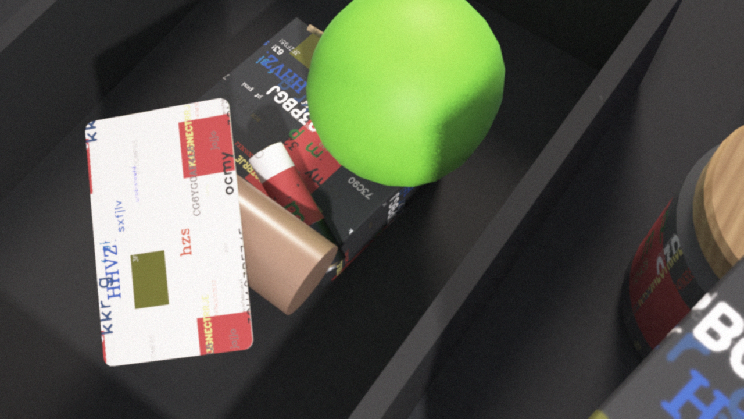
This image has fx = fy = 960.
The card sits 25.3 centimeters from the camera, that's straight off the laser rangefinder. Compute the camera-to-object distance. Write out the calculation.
Distance = 25.3 cm (given)
Answer: 25.3 cm
